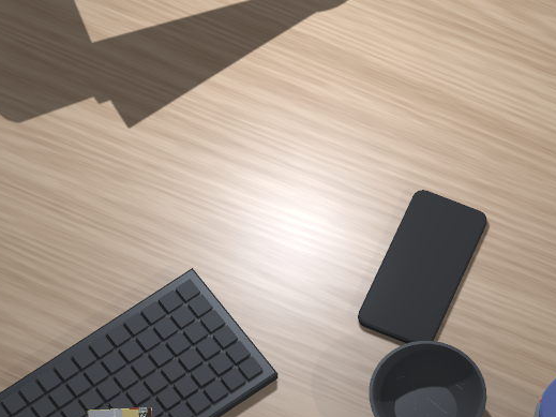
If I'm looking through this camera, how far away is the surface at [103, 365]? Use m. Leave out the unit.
3.48
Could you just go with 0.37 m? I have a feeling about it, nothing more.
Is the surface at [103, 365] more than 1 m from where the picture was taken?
yes
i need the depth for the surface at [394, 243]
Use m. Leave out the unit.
3.54
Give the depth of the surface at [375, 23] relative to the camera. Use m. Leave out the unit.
3.66
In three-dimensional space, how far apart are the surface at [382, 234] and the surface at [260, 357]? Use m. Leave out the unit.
0.17
